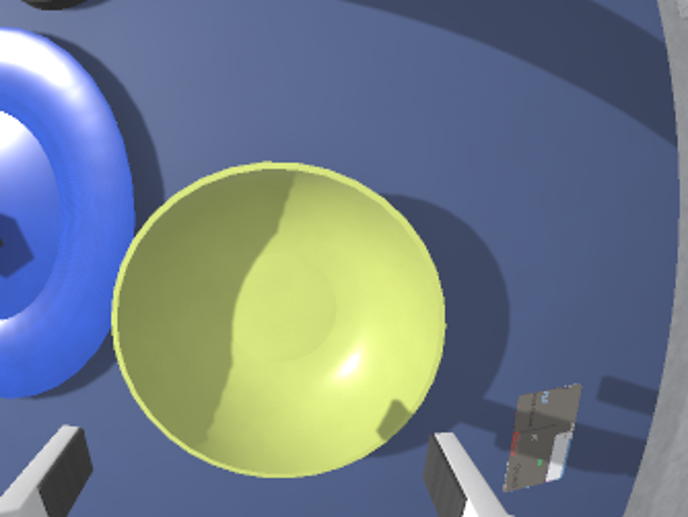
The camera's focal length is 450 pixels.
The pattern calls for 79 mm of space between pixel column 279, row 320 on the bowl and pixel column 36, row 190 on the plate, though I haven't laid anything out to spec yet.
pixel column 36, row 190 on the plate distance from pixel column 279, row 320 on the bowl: 165 mm.
